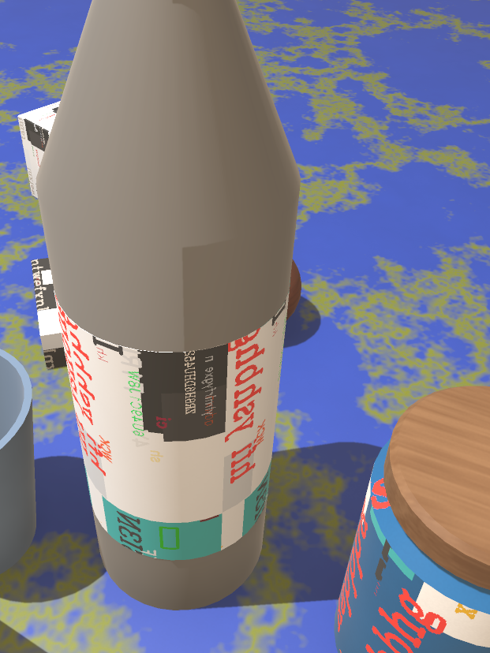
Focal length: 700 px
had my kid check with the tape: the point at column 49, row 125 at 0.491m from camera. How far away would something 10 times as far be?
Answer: 4.91m.
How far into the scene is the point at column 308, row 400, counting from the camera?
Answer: 0.391m.
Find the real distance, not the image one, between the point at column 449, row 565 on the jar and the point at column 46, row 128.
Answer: 0.407m.
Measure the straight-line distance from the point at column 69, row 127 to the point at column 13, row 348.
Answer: 0.263m.
